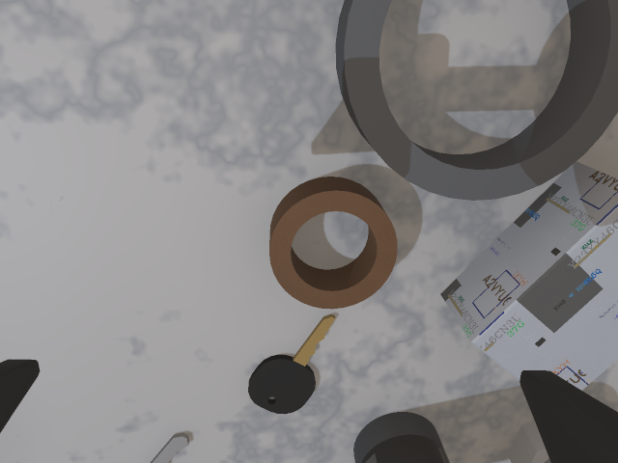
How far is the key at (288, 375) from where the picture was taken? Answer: roughly 22.5 centimetres
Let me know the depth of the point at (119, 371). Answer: roughly 22.2 centimetres
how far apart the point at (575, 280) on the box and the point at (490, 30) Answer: roughly 9.4 centimetres
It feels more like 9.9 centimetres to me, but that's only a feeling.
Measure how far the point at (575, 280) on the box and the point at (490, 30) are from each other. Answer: roughly 9.4 centimetres
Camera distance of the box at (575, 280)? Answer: roughly 17.6 centimetres
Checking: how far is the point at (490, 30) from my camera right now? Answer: roughly 18.1 centimetres
